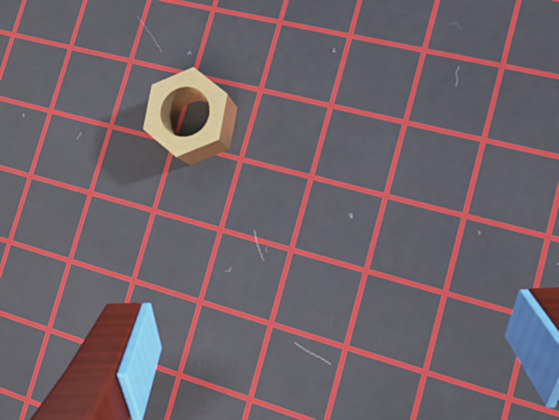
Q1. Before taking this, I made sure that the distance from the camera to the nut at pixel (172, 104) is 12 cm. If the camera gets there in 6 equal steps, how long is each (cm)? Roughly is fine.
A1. 2 cm

